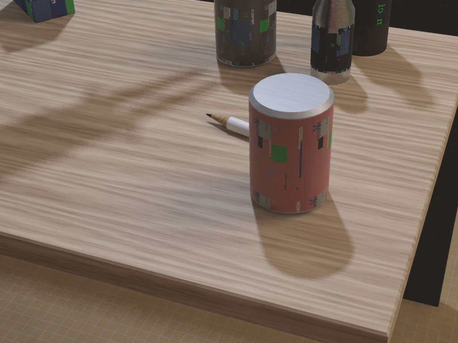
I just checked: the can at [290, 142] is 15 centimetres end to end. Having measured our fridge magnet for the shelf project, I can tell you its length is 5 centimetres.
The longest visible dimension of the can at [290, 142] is 15 centimetres.
